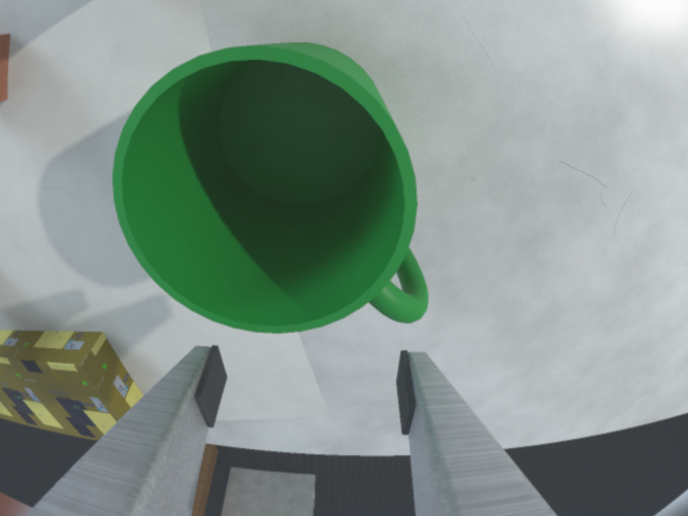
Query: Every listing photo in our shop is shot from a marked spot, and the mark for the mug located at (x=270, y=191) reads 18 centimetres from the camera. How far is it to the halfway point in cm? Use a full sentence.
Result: That comes to 9 centimetres.
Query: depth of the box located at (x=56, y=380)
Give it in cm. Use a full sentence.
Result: In camera coordinates, the box located at (x=56, y=380) has a depth of 22 centimetres.
